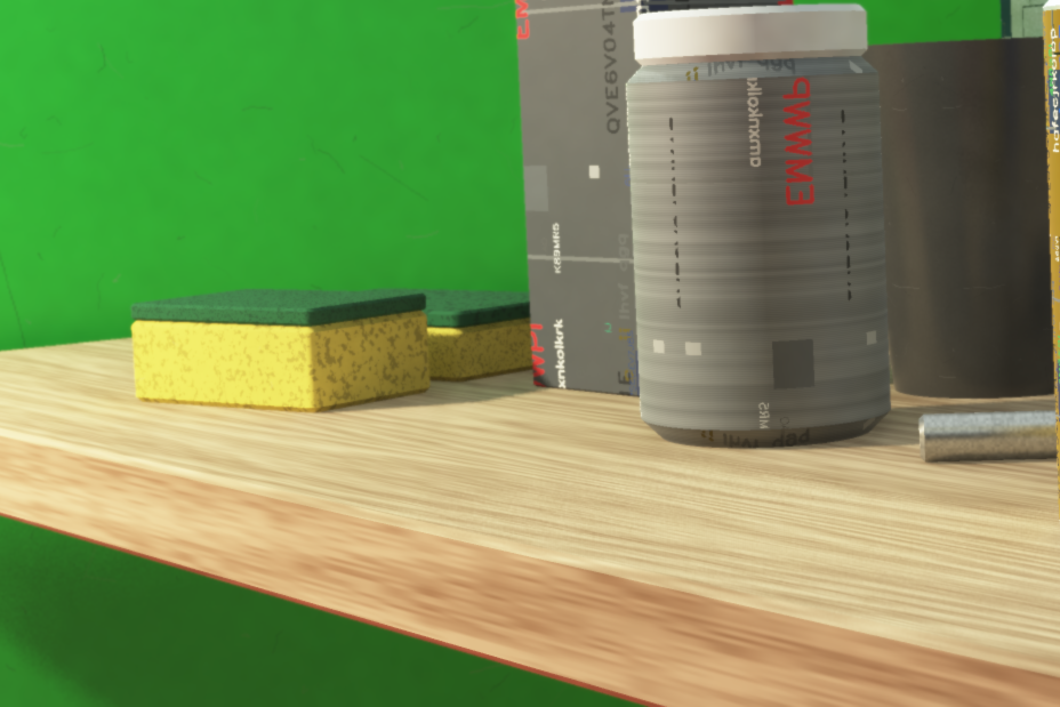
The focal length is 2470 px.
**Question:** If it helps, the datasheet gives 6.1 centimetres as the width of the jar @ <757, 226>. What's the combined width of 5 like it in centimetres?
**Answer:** 30.5 centimetres

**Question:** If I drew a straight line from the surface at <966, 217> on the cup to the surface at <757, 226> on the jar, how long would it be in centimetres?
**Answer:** 9.3 centimetres

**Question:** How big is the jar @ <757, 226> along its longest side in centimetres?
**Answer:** 10.5 centimetres

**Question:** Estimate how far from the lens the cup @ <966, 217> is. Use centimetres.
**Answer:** 65.6 centimetres

